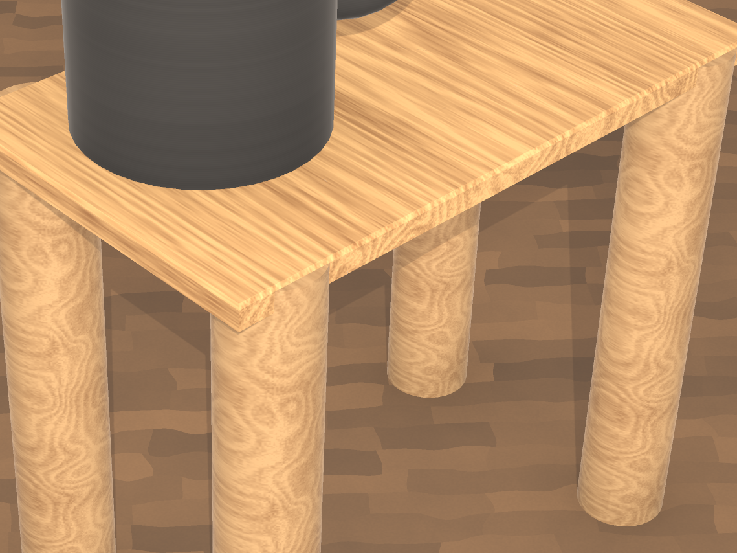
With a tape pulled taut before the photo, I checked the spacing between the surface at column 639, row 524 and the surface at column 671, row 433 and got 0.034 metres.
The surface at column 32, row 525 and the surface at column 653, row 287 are 0.191 metres apart.
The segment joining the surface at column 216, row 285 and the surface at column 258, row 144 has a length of 0.044 metres.
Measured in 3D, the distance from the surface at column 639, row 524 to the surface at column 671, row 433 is 0.034 metres.
